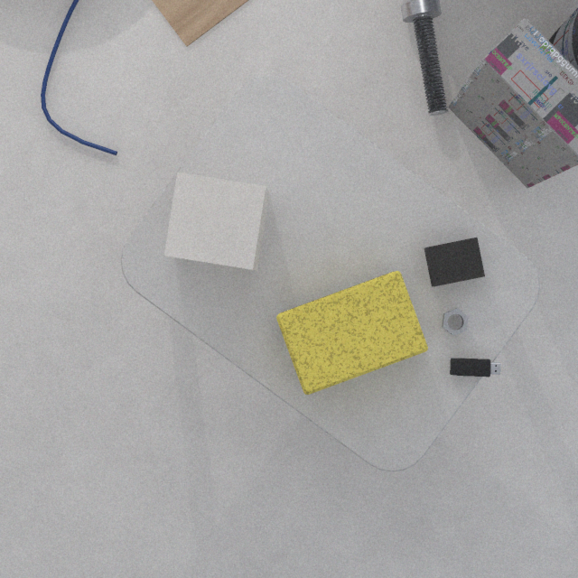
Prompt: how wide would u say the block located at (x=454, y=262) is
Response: 3.6 cm.

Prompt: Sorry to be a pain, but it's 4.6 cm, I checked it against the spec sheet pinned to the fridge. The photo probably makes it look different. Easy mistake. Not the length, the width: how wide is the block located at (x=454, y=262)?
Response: 4.6 cm.

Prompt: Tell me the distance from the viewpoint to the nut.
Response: 95.1 cm.

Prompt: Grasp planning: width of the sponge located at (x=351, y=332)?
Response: 7.2 cm.

